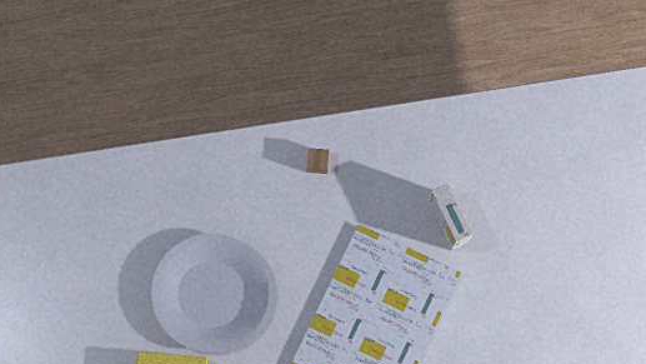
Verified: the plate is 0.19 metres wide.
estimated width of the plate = 0.19 metres
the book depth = 2.74 metres
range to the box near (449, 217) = 2.7 metres
